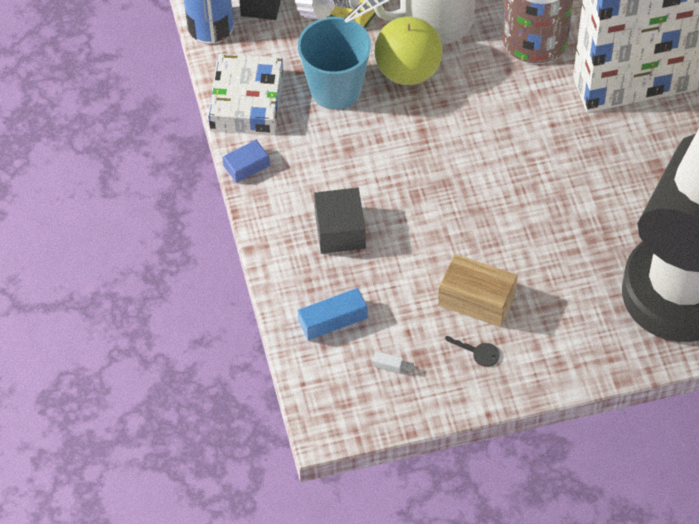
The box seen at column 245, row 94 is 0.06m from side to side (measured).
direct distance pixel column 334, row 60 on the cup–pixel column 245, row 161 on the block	0.14m
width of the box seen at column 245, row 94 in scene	0.06m
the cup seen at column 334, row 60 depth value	1.79m
